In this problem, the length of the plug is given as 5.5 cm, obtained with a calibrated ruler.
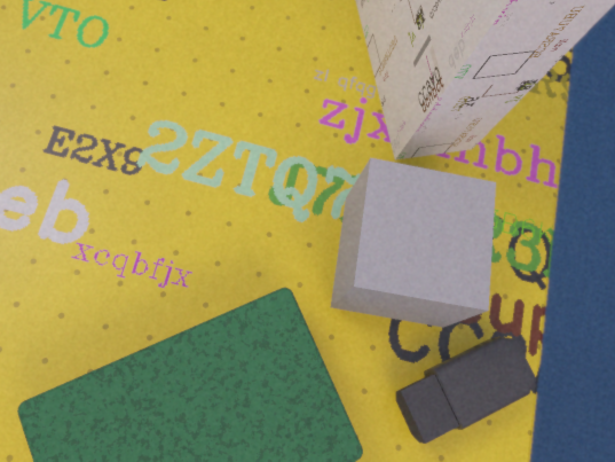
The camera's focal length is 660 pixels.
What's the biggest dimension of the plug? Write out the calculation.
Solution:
True size ≈ 5.5 cm, as given
So the length is 5.5 cm.
